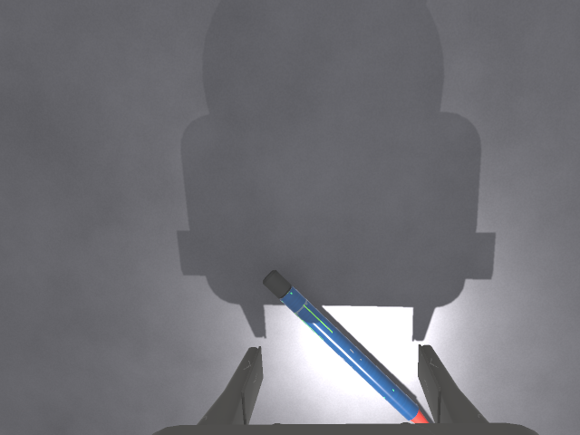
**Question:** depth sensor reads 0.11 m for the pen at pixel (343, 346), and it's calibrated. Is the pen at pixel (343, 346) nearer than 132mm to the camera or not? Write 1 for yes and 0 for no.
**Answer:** 1

